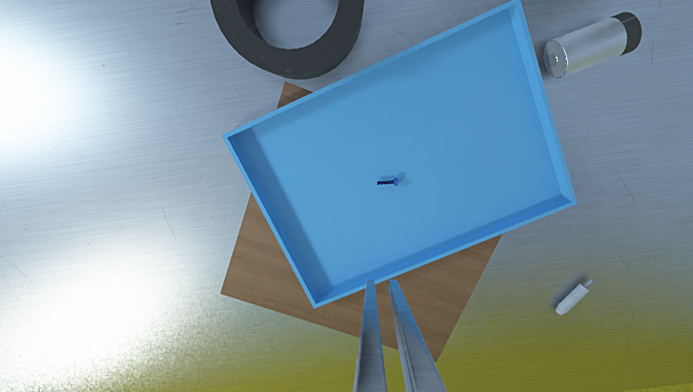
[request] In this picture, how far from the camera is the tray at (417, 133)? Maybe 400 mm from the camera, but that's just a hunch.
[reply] 317 mm.
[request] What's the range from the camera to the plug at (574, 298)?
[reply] 352 mm.
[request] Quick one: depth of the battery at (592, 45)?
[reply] 268 mm.
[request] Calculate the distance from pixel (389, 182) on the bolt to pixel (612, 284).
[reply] 270 mm.
